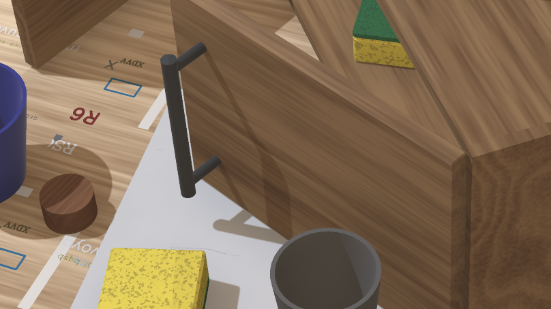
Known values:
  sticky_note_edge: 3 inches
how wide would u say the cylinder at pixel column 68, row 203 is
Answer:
1.5 inches
